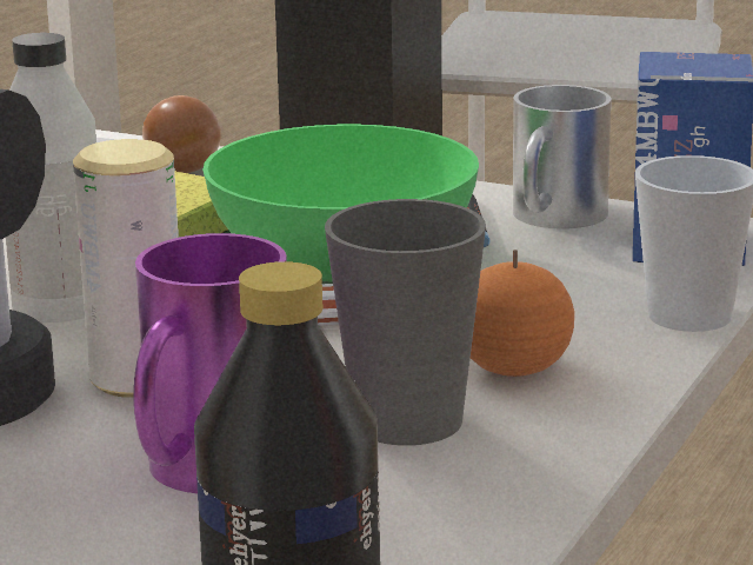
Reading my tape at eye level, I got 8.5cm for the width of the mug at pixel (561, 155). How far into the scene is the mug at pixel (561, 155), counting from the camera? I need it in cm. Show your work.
True span = 8.5 cm (your figure)
Endpoints: (513, 156), (608, 156)
Span in pixels = 608 - 513 = 95 px
Focal length: about 1960 px
Depth = focal length * true span / span in pixels = 1960 * 8.5 / 95 = 175.4 cm
